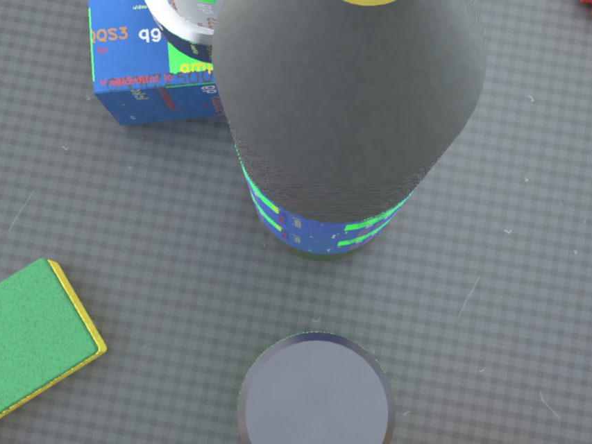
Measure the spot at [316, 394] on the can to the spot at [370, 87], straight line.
183mm
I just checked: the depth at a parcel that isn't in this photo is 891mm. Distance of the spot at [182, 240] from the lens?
454mm
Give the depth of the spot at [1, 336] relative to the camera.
420mm
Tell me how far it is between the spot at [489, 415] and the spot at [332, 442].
149mm
